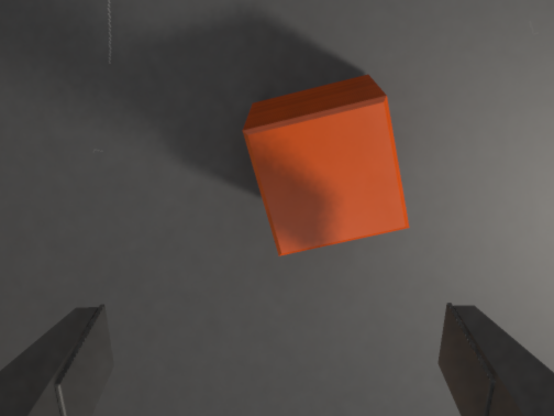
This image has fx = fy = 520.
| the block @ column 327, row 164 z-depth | 130 millimeters |
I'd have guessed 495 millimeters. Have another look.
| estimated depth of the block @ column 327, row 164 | 130 millimeters |
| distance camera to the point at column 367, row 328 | 191 millimeters |
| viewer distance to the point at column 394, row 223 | 135 millimeters |
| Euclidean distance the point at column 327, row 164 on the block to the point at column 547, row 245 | 96 millimeters |
